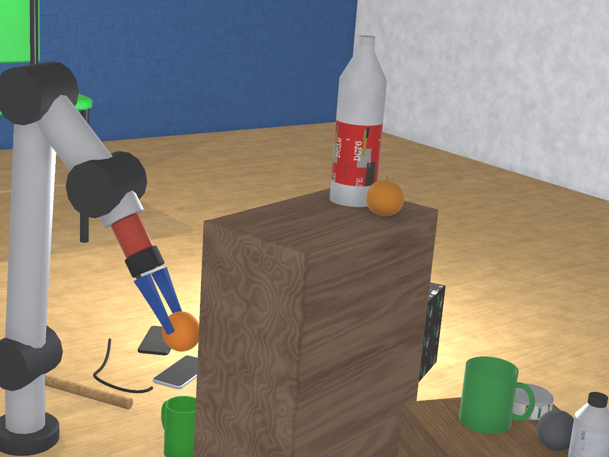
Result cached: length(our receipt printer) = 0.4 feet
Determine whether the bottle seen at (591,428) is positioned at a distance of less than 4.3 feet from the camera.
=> No
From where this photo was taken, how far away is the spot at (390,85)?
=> 17 feet
